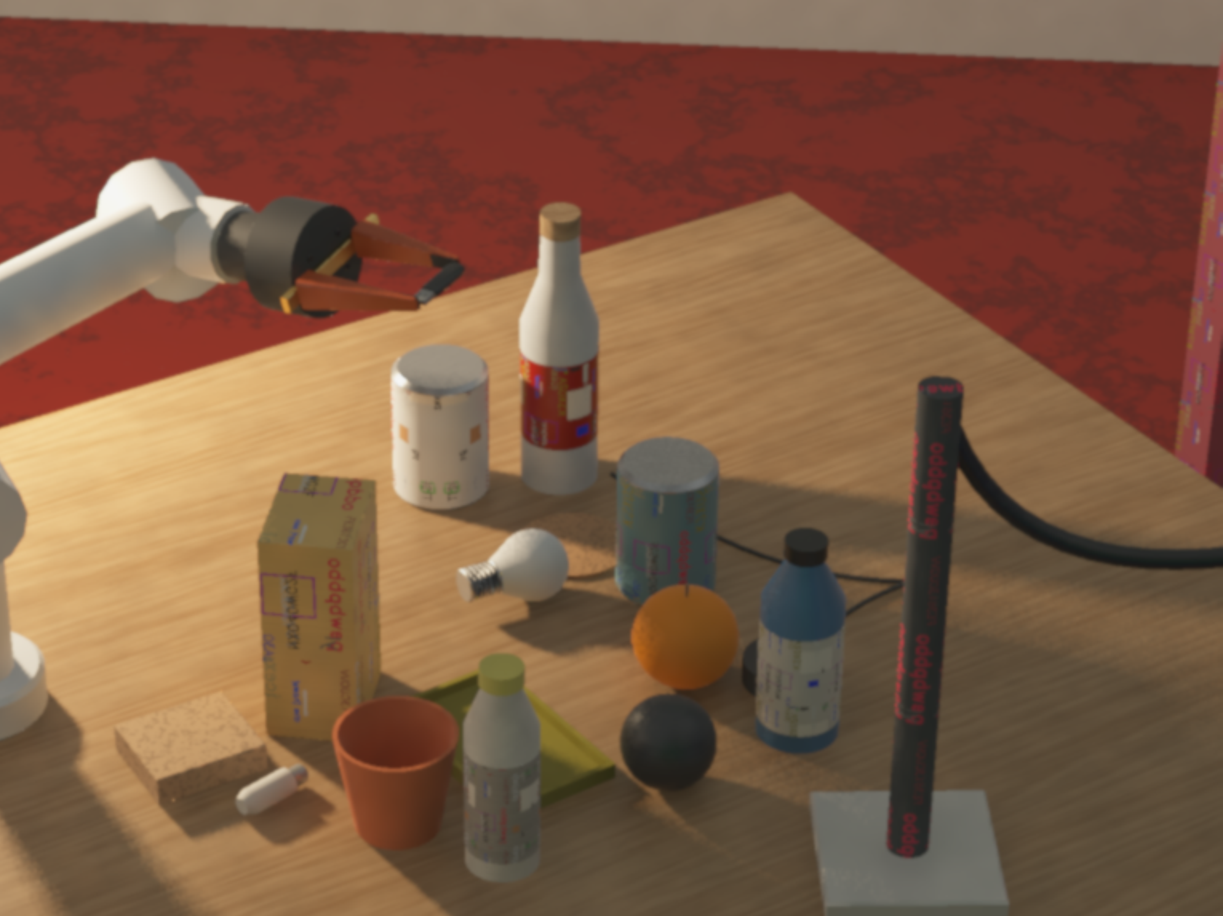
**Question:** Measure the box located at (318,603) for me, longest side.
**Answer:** 0.18m

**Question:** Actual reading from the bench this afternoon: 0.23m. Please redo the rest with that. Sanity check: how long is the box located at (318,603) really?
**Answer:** 0.23m

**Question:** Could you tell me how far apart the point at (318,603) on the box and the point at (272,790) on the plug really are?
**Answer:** 0.16m

